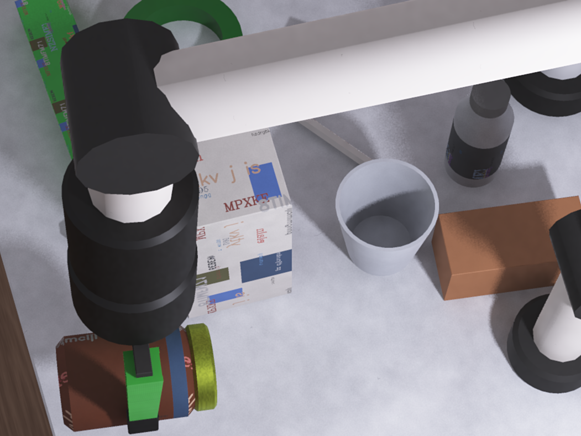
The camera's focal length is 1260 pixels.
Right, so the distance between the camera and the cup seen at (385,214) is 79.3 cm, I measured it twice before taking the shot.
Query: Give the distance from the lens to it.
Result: 79.3 cm
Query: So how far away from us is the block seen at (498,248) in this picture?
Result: approx. 74.4 cm
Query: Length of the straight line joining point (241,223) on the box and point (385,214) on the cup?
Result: approx. 15.2 cm
